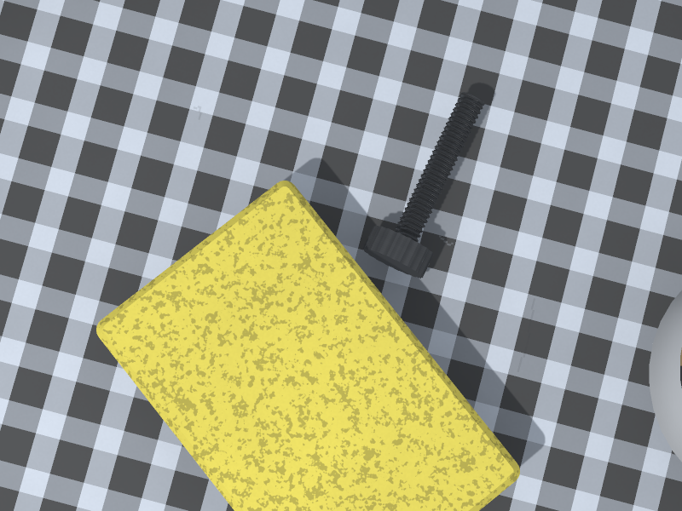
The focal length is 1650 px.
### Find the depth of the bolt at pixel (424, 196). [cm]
47.3 cm from the camera.

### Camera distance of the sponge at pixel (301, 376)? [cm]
That's 45.3 cm.

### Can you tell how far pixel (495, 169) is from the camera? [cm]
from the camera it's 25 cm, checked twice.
Depth: 25 cm.

